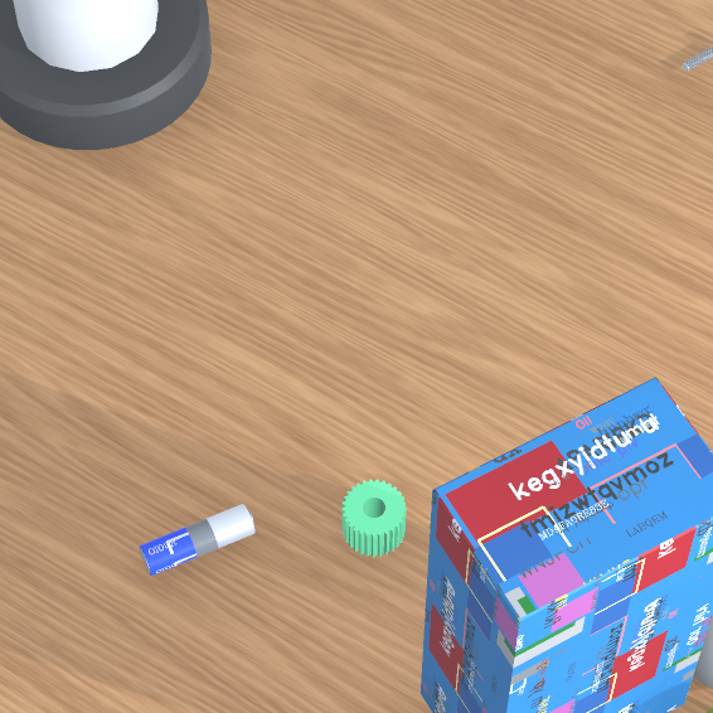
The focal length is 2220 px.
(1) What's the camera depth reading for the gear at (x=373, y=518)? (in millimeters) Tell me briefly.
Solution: Looks like 968 mm.
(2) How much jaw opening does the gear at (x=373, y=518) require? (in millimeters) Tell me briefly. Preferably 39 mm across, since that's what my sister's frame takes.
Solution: Just about 27 mm.
